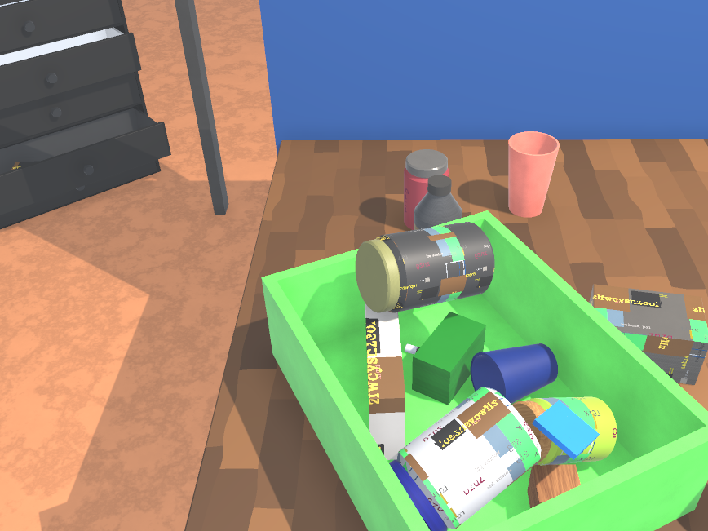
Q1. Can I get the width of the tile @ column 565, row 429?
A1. My estimate is 4.9cm.

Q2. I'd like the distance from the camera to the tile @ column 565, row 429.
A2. The tile @ column 565, row 429 sits about 68.7cm away.

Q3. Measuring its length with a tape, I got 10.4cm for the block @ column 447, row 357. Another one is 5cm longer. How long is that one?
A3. Going by the figure you gave, it's 15.4cm.

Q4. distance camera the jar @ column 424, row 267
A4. 77.6cm from the camera.

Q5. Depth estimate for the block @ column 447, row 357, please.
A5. The camera is 82.6cm from the block @ column 447, row 357.

